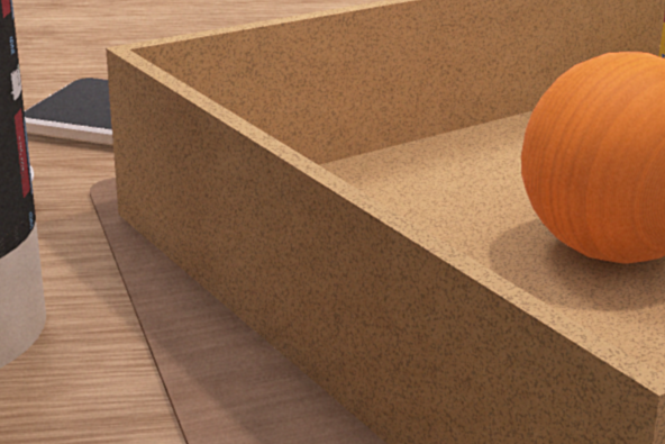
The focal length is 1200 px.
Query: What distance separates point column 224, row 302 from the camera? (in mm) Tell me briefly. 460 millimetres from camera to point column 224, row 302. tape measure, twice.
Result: Using the given value, 460 millimetres.
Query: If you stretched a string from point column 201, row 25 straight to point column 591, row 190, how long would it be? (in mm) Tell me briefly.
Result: Straight line: 416 millimetres.
